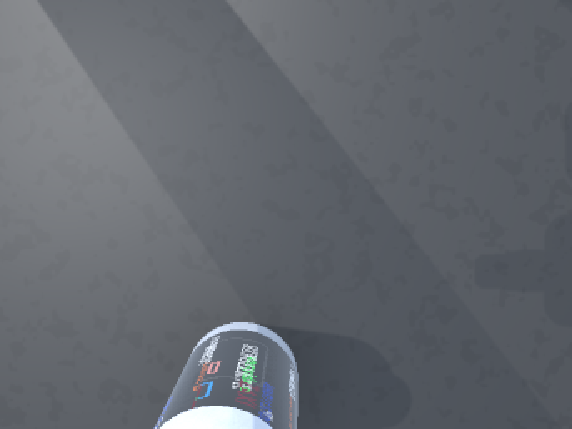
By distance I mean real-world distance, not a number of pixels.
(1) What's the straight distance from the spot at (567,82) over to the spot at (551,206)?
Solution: 6.8 centimetres
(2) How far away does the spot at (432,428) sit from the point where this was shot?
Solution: 39.1 centimetres
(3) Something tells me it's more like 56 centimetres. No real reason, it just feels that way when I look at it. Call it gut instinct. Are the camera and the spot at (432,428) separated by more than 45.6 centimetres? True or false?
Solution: false
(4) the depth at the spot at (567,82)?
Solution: 36.7 centimetres
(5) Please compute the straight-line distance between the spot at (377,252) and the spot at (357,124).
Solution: 7.2 centimetres
